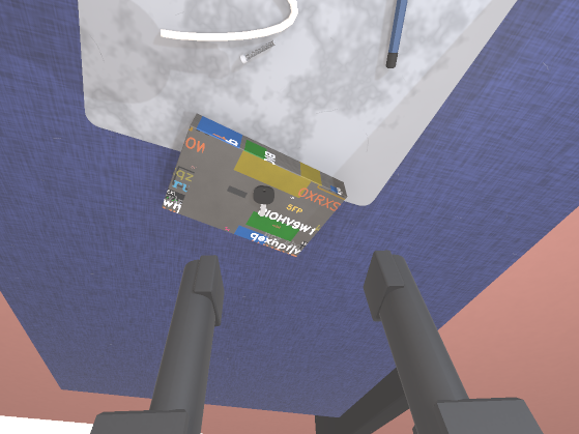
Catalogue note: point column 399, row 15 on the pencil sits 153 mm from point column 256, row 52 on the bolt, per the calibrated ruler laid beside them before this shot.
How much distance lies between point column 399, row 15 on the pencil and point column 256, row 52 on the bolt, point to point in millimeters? 153 mm
